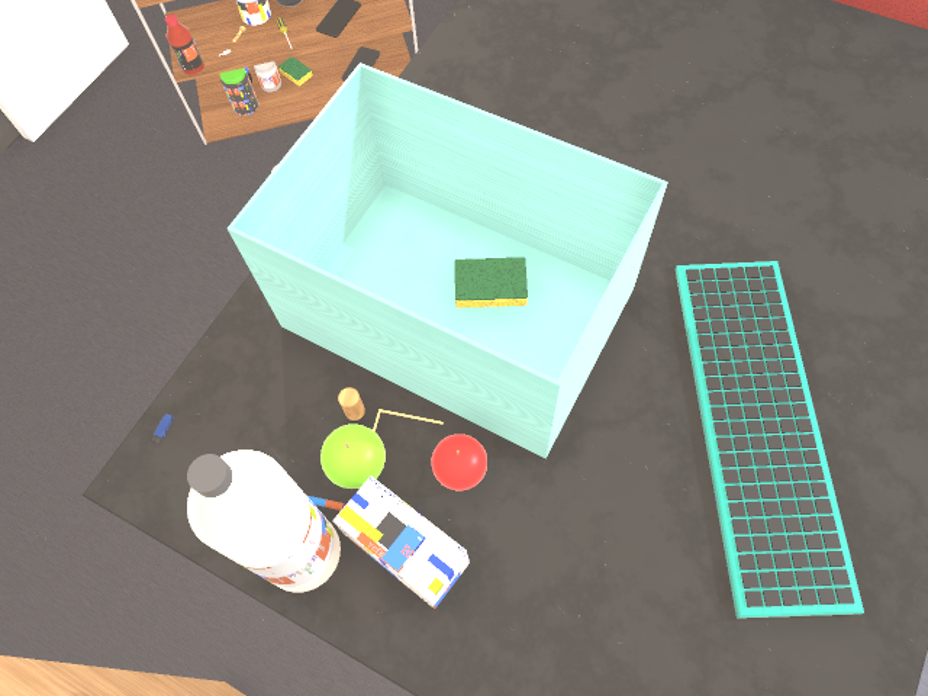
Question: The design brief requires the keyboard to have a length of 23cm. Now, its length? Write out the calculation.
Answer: Depth: about 88.2 cm
Endpoints: (738, 262), (800, 615)
Span in the image = sqrt((800 - 738)^2 + (615 - 262)^2) = 358 px
Focal length: about 760 px
Physical span = depth * span in the image / focal length = 88.2 * 358 / 760 = 41.5 cm
